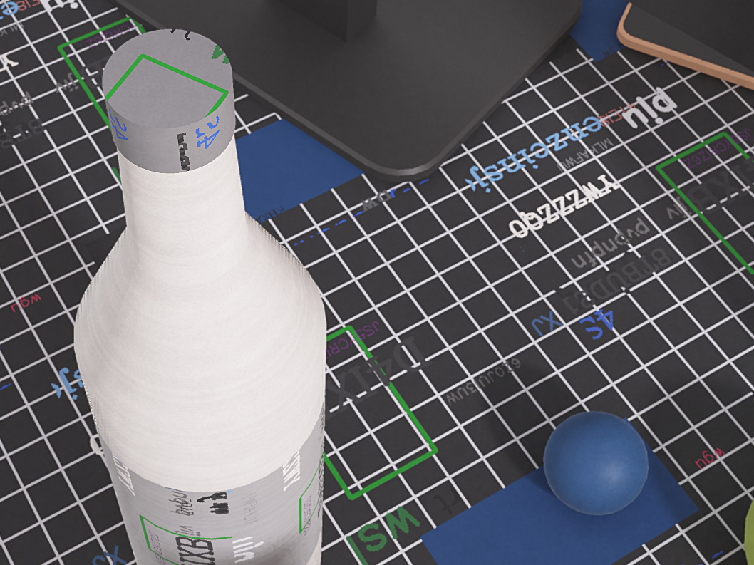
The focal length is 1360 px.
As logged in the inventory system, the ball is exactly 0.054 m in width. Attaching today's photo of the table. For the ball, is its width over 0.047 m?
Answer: yes
